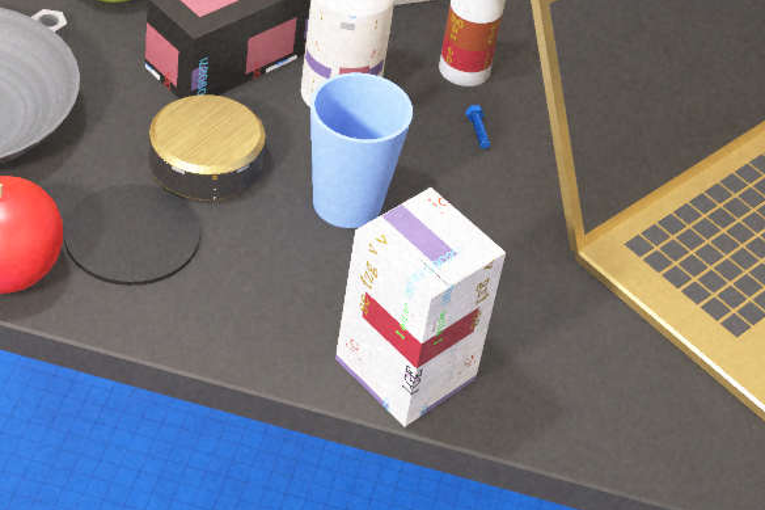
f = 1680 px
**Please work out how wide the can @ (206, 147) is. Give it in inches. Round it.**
3

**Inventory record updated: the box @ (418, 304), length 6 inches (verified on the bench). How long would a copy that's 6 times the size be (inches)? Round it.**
36

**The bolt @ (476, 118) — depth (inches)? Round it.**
54

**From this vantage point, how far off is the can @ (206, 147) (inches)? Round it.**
50

